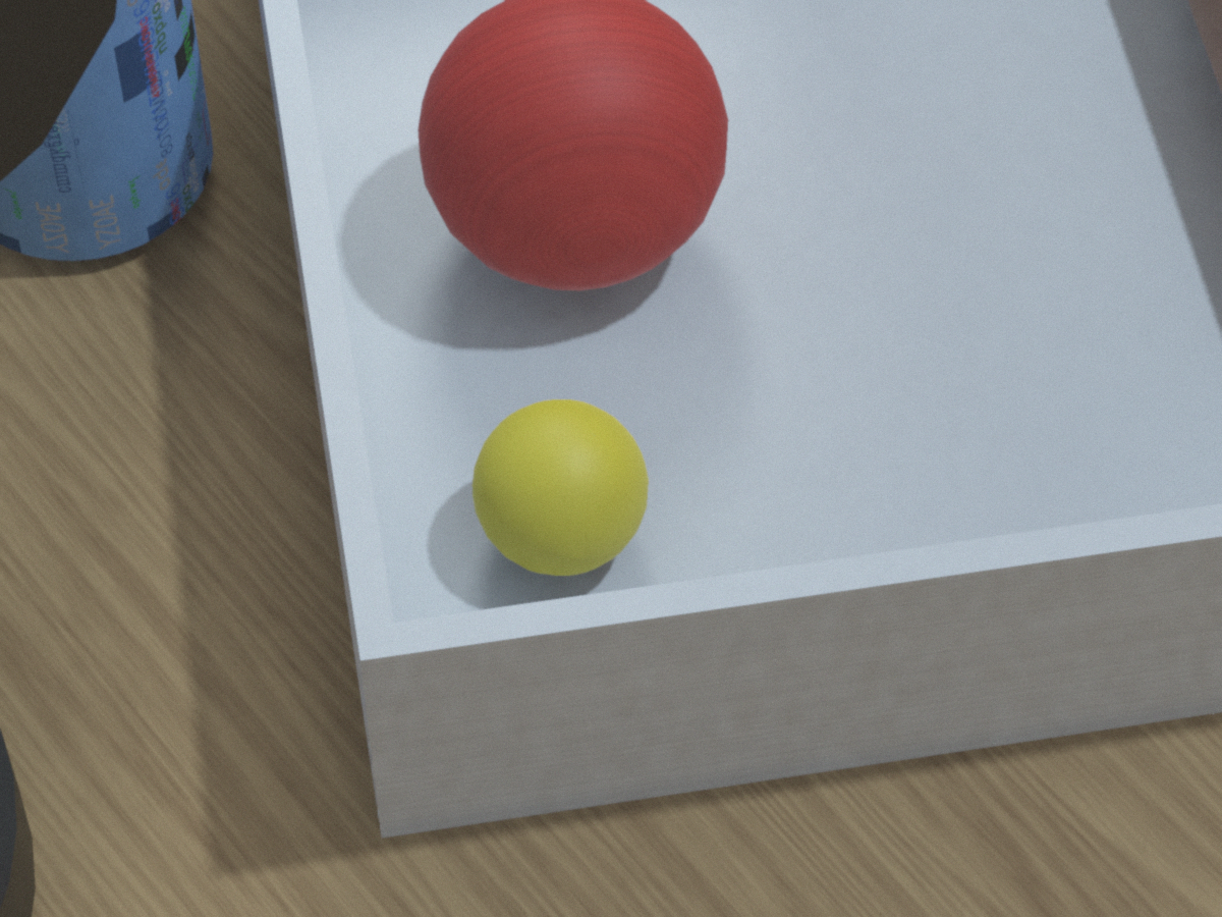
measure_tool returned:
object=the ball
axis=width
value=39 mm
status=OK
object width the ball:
39 mm
